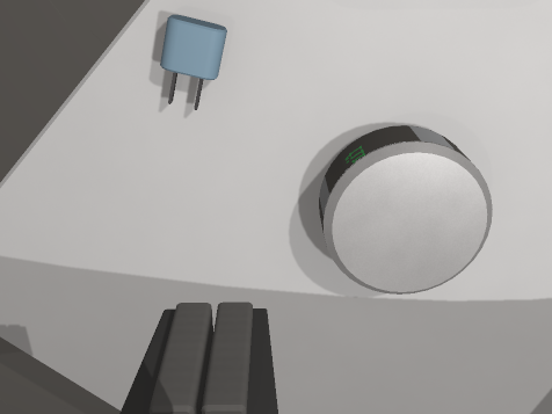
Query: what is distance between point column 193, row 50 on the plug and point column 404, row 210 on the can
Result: 126 millimetres
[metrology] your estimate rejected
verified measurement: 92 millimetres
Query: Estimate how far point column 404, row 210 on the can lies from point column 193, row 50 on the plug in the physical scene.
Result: 92 millimetres
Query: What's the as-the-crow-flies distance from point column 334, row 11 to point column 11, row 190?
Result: 142 millimetres
